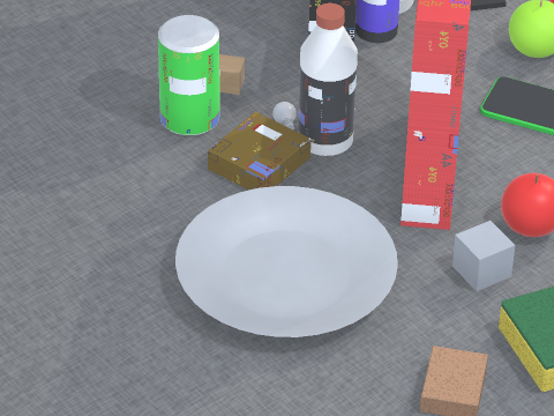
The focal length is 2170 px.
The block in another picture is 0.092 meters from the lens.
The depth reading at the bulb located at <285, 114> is 2.4 meters.
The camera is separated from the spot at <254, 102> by 2.45 meters.
